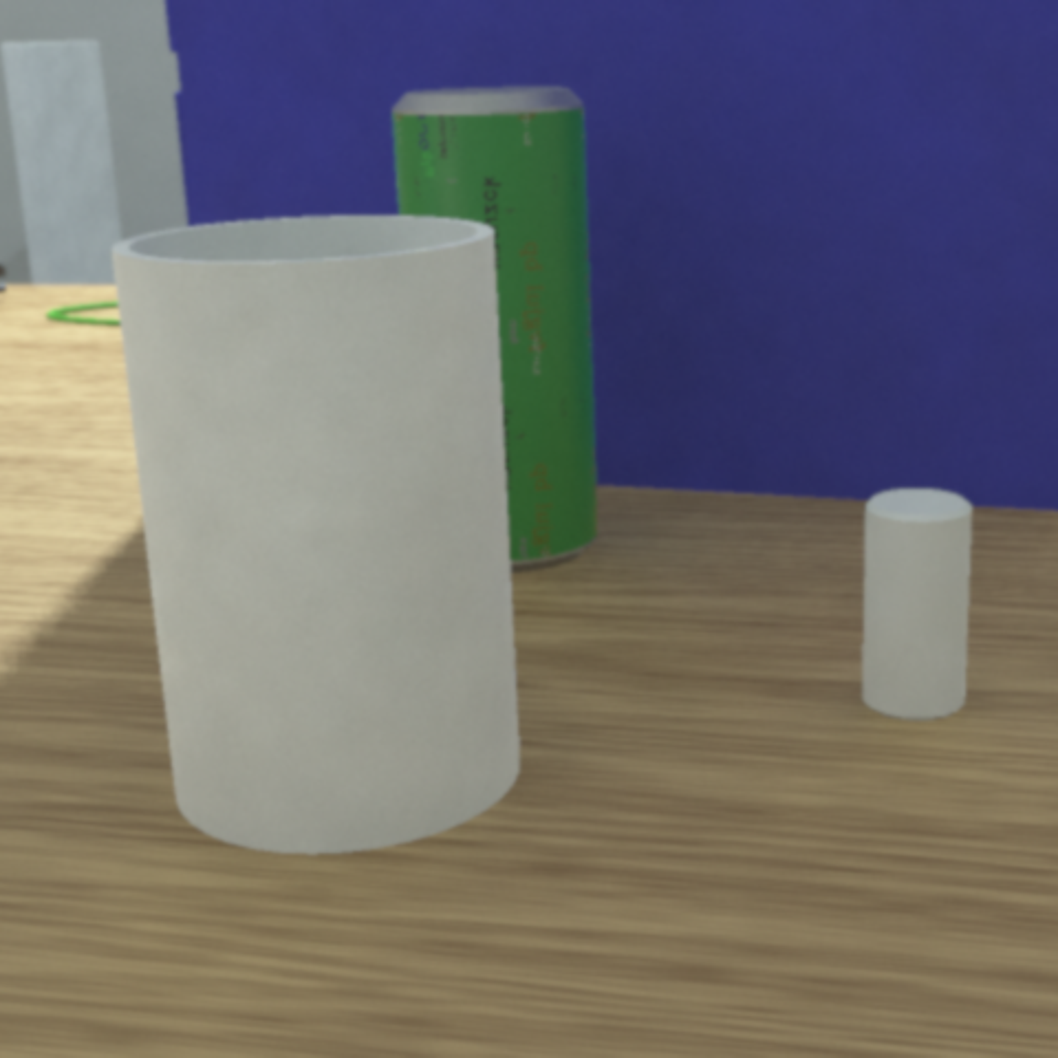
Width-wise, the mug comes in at 6.8cm.
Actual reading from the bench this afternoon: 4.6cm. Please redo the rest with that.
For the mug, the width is 4.6cm.
